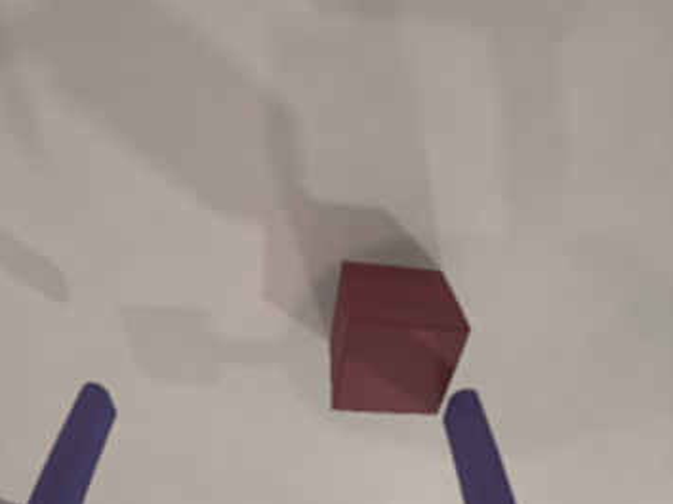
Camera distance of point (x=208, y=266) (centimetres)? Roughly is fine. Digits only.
14
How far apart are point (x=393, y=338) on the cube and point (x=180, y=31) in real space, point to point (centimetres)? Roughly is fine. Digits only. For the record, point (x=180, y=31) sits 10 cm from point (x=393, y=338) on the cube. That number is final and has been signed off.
10
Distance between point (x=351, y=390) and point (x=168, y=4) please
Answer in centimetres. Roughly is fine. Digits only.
12
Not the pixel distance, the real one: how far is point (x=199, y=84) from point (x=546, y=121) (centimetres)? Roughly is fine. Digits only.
10
